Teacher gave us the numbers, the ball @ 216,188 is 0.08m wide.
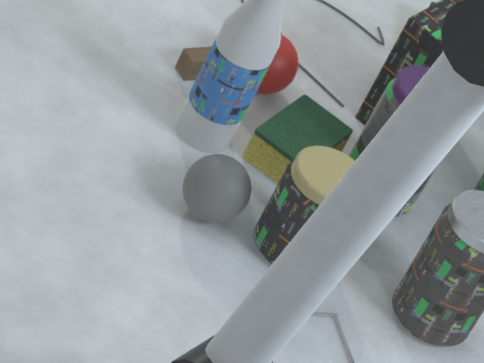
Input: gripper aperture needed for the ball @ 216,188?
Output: 0.08m.
